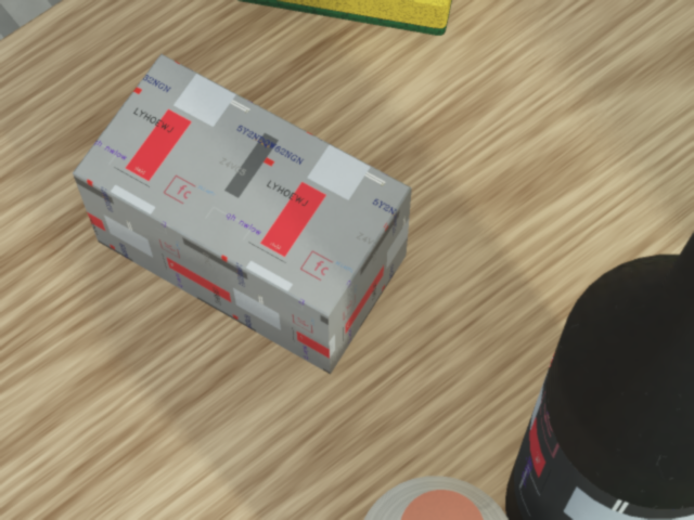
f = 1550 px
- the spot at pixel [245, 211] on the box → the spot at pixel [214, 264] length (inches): 1.1
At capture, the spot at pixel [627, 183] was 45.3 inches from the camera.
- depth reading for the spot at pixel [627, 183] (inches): 45.3
